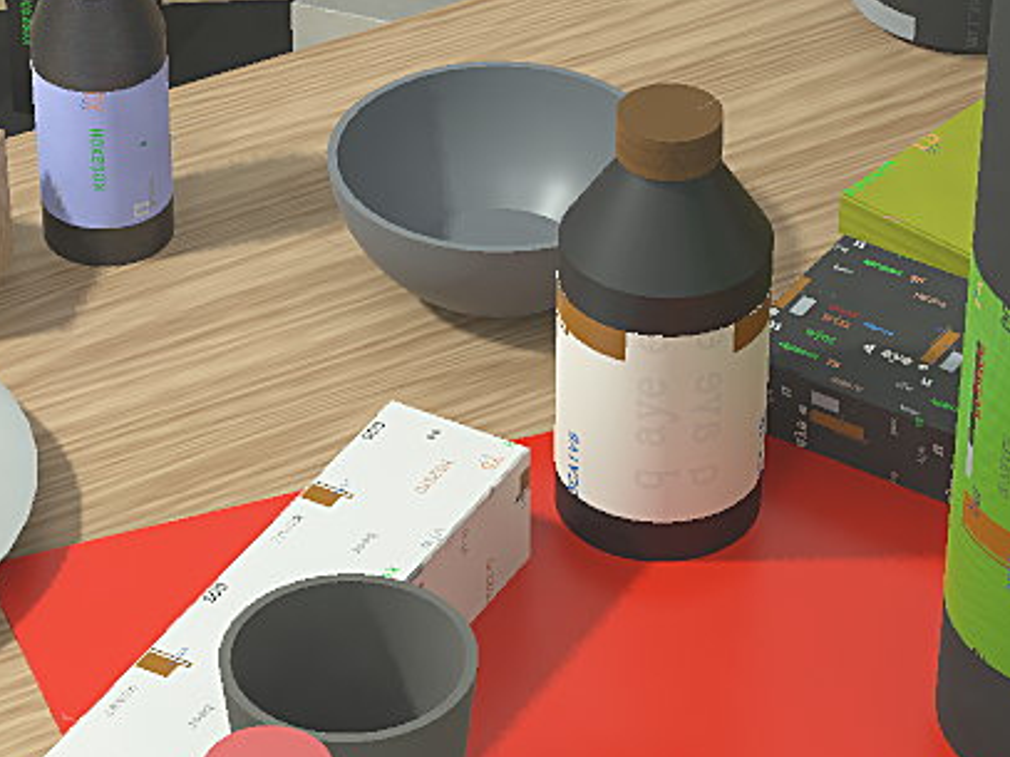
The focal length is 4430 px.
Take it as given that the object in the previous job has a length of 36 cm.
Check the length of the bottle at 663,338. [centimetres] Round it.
The span of the bottle at 663,338 along its longest direction is 14 cm.
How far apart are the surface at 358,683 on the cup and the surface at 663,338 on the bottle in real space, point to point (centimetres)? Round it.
Measured point to point, the surface at 358,683 on the cup and the surface at 663,338 on the bottle are 15 cm apart.
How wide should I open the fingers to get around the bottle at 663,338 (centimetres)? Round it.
Edge to edge, the bottle at 663,338 spans 6 cm.
